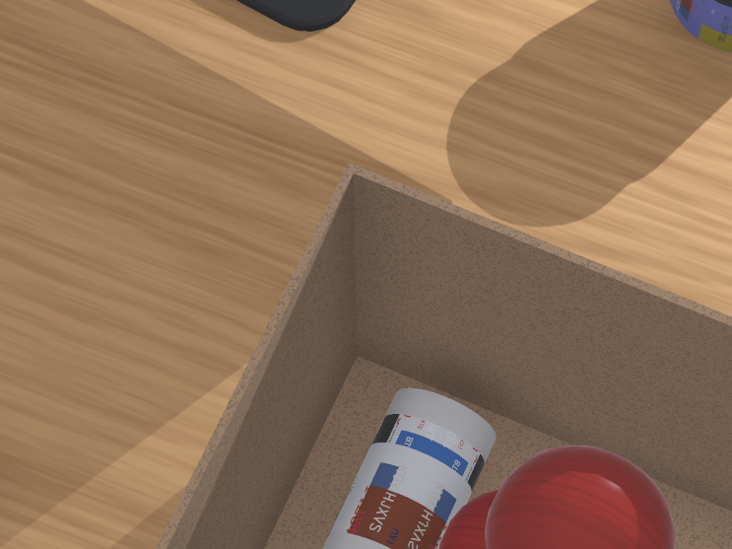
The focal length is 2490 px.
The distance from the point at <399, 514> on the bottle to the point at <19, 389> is 22 cm.
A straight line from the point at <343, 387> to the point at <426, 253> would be 16.8 cm long.
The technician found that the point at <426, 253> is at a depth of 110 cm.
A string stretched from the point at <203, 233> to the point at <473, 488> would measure 20.3 cm.
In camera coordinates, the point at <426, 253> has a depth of 110 cm.
